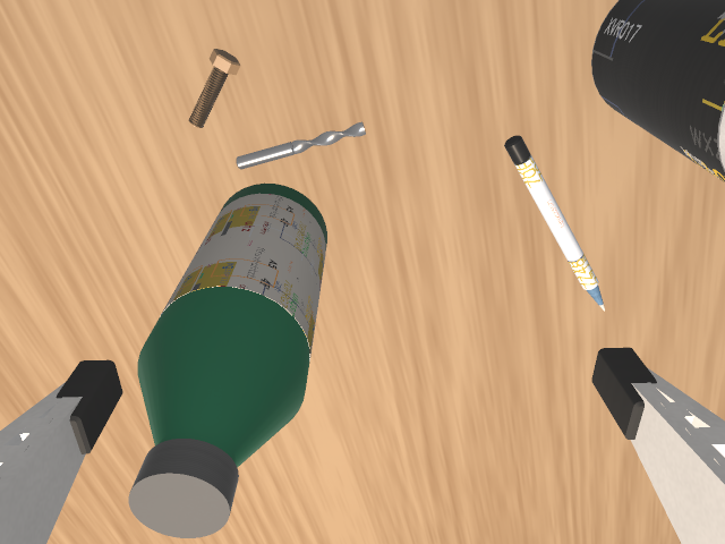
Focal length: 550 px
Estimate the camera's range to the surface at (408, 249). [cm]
About 32.5 cm.
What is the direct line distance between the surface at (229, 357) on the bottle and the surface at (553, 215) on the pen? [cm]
About 19.8 cm.
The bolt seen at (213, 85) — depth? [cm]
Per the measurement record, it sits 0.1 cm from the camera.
0.1 cm can't be right. It looks like about 27 cm.
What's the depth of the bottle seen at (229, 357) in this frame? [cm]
About 18.9 cm.
